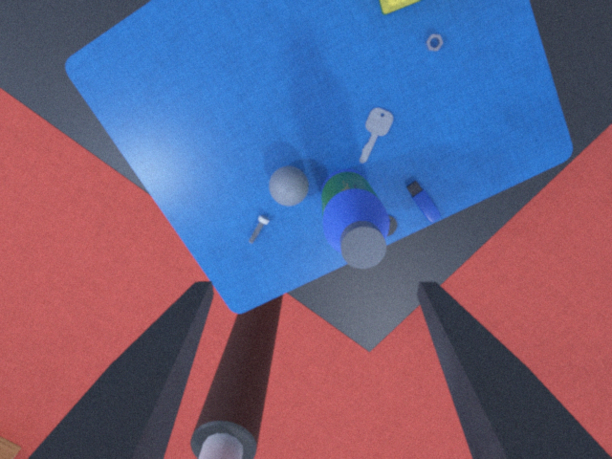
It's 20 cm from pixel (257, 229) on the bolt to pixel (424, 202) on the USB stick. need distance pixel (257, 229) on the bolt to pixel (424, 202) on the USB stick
20 cm
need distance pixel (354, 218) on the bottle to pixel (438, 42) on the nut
around 23 cm
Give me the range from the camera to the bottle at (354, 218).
around 28 cm
